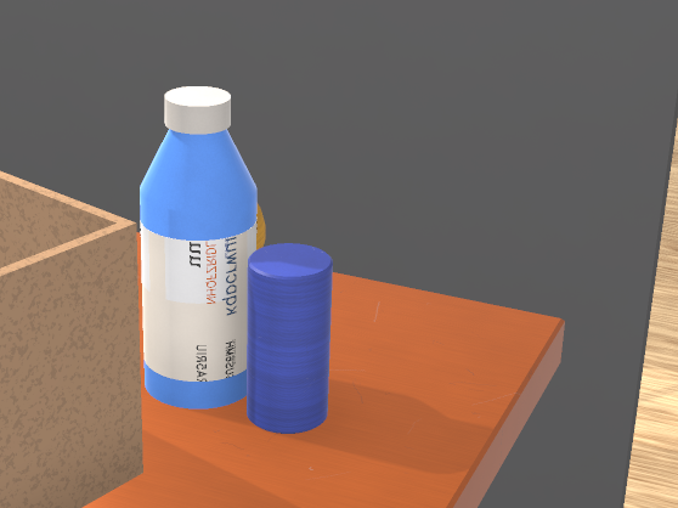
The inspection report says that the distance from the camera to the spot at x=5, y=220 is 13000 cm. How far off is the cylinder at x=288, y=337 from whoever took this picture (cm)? Close to 64.6 cm.
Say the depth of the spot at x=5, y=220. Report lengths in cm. It looks closer to 63.2 cm, so I'd double-check that 13000 cm.
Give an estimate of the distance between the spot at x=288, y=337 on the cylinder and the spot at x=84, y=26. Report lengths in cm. ~55.8 cm
